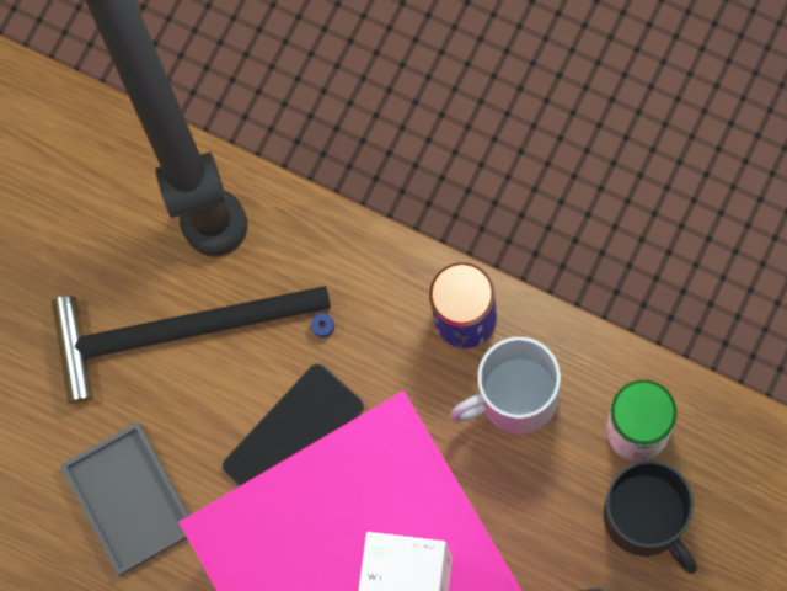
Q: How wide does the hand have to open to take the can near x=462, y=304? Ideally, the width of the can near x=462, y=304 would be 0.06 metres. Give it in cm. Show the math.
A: Depth ≈ 203.0 cm
Edges: (431, 308), (495, 302)
Span in the image = √((495 − 431)² + (308 − 302)²) = 64 px
Focal length ≈ 2030 px
Actual span = depth × span in the image / focal length = 203.0 × 64 / 2030 = 6.4 cm
